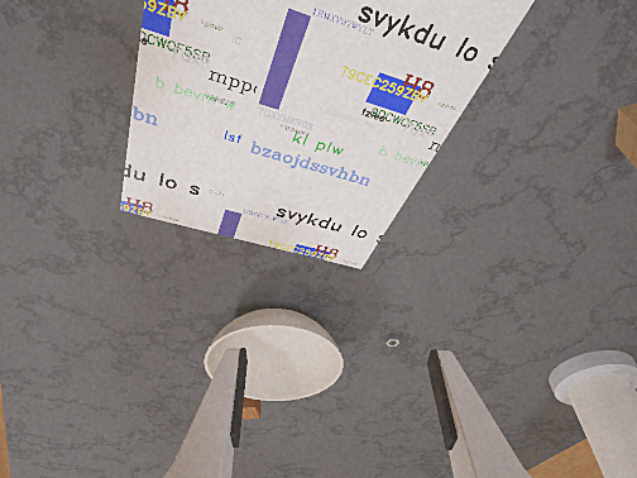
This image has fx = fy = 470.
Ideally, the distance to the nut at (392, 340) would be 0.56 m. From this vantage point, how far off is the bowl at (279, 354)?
approx. 0.505 m
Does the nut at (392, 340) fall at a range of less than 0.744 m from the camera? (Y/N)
Y
